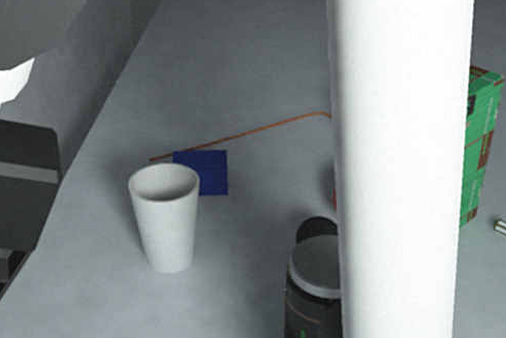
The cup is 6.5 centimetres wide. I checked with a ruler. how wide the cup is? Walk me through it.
True size = 6.5 cm (given)
So the width is 6.5 cm.
